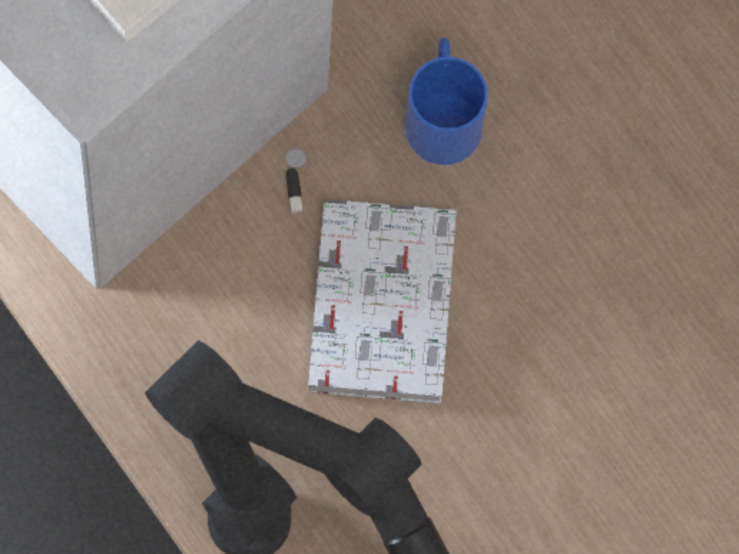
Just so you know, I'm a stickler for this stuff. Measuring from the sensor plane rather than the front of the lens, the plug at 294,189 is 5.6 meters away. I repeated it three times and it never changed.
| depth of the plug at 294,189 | 5.6 meters. |
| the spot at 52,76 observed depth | 5.06 meters. |
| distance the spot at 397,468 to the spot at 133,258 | 0.57 meters. |
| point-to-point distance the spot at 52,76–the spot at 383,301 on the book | 0.66 meters. |
